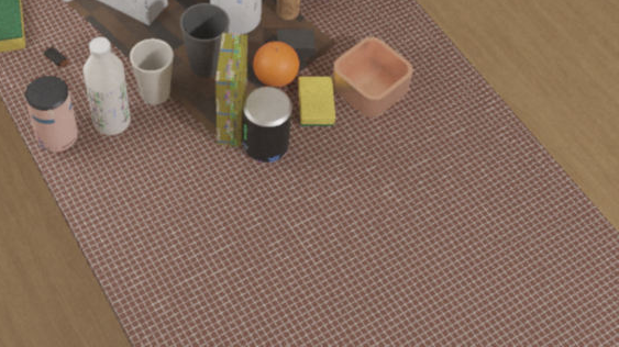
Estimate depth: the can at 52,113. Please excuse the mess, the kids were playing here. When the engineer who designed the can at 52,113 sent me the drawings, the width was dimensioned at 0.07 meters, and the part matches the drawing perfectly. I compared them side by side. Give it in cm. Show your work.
Physical size = 7.0 cm (your figure)
Edges: (30, 118), (71, 109)
Apparent size = √((71 − 30)² + (118 − 109)²) = 42 px
Focal length ≈ 1050 px
Depth = focal length × physical size ÷ apparent size = 1050 × 7.0 ÷ 42 = 175.0 cm
